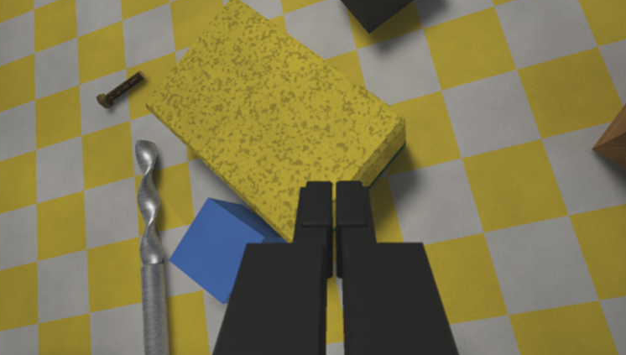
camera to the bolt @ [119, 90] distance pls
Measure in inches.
8.1

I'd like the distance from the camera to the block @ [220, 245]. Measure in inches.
5.6

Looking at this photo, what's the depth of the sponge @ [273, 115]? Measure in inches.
5.6

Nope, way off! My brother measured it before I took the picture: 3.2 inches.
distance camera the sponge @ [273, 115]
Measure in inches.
3.2

